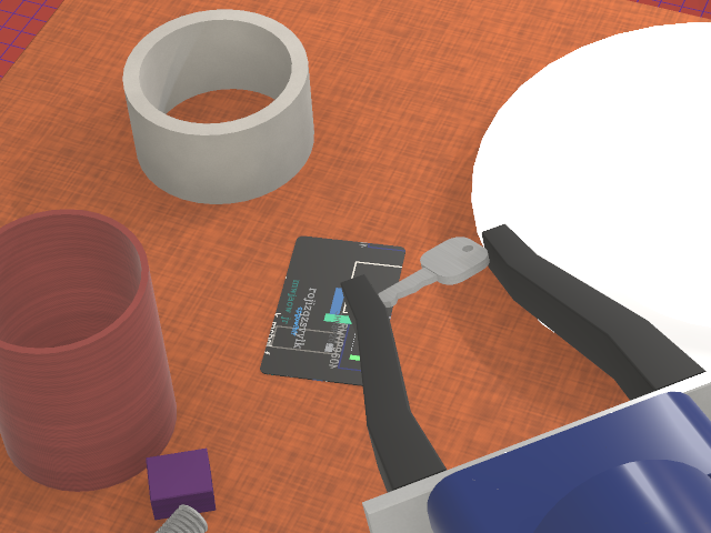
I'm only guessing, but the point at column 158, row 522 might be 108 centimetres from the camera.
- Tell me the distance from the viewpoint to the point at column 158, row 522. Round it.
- 77 centimetres
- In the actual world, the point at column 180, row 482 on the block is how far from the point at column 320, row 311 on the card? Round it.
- 12 centimetres
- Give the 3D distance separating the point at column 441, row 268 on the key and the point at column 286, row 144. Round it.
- 27 centimetres
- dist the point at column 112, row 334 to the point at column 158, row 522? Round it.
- 10 centimetres
